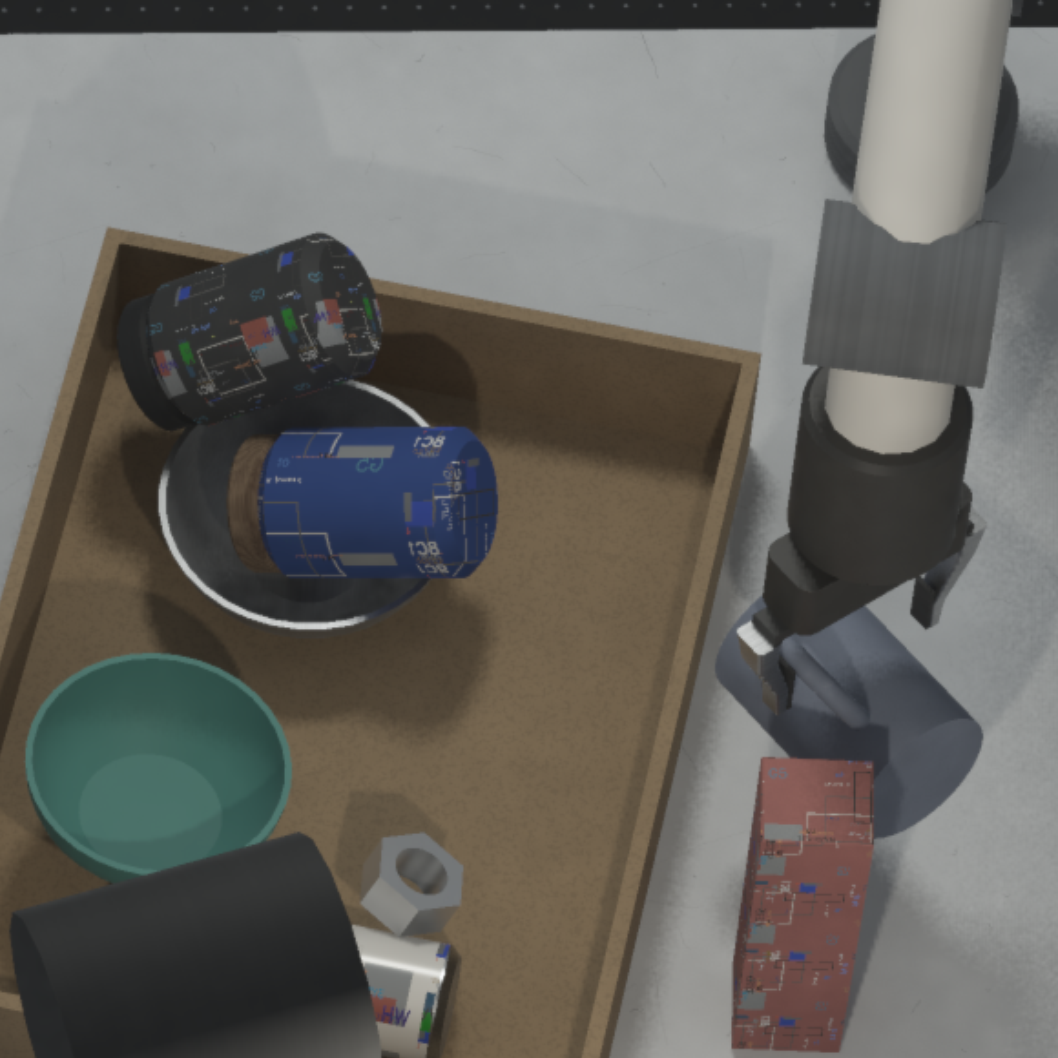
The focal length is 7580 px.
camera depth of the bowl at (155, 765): 3.32 meters
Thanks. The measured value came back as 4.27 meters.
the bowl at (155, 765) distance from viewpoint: 4.27 meters
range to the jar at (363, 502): 4.26 meters
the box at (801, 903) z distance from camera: 4.08 meters
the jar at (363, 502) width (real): 0.08 meters
